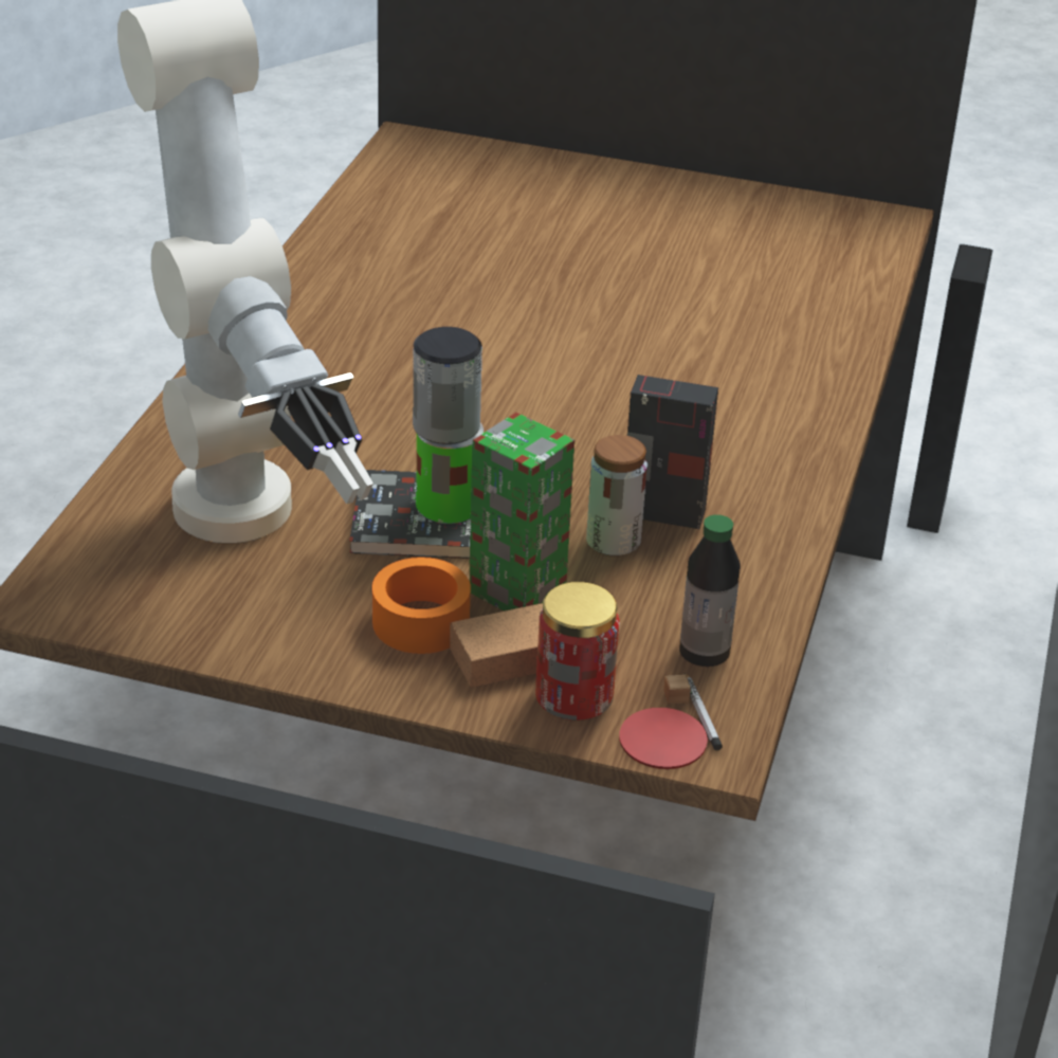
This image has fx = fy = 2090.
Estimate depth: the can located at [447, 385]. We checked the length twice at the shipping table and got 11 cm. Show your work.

Physical size = 11.0 cm (your figure)
Endpoints: (447, 327), (447, 443)
Apparent size = 443 - 327 = 116 px
Depth = focal length * physical size / apparent size = 2090 * 11.0 / 116 = 198.2 cm
